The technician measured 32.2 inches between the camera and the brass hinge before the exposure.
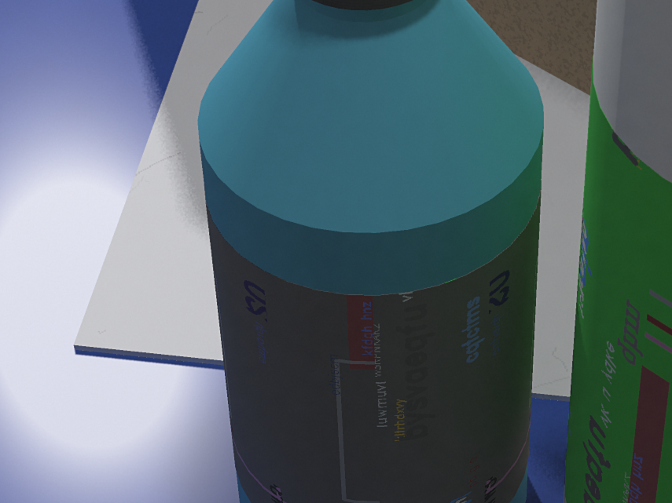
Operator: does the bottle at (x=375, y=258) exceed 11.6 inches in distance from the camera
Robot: yes
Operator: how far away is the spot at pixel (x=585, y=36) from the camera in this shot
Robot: 21.7 inches
